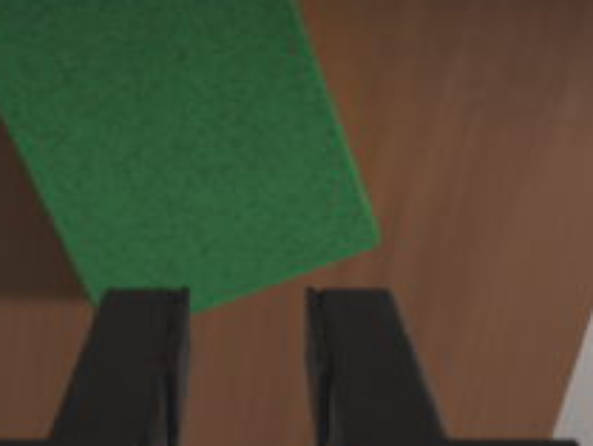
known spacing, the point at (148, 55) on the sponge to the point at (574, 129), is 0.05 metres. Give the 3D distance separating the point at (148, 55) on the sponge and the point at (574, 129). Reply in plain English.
No need to estimate: it's 0.05 metres.
